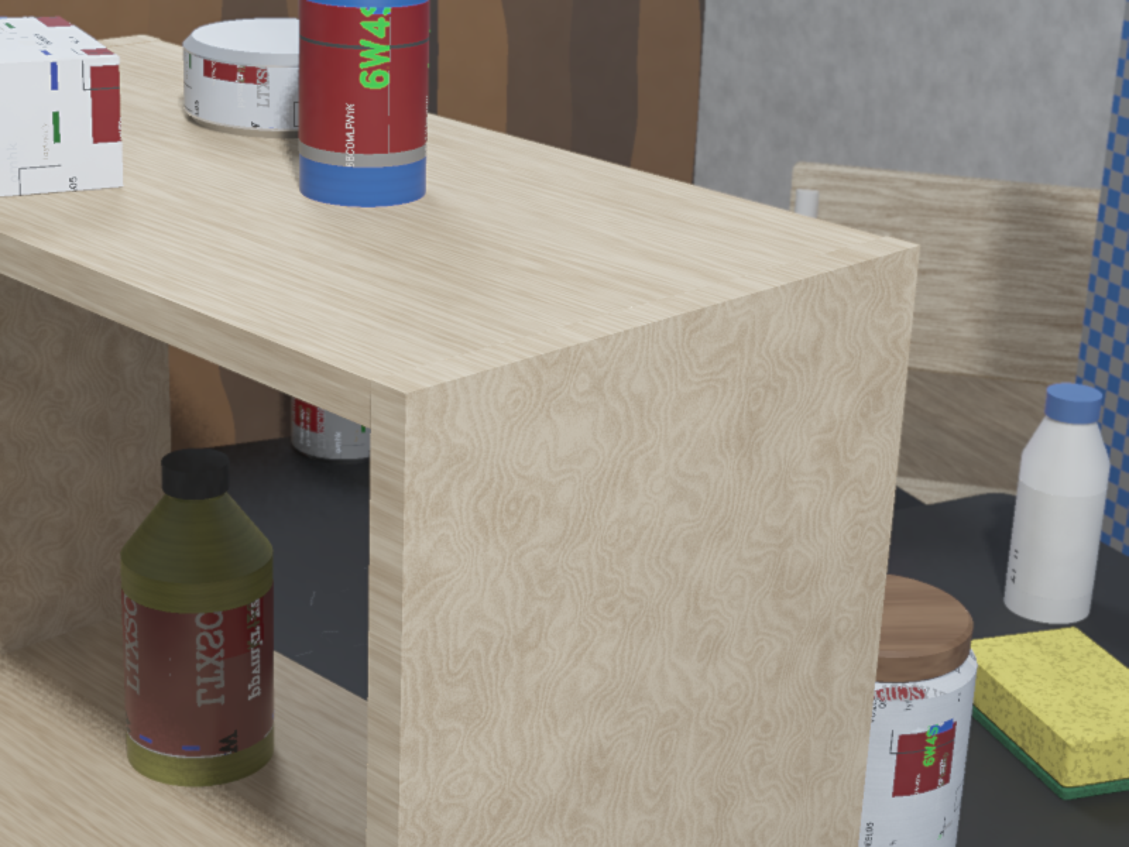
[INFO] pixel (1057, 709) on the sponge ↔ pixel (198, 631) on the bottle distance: 41.6 cm
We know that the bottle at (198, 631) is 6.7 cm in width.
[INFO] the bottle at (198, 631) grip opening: 6.7 cm
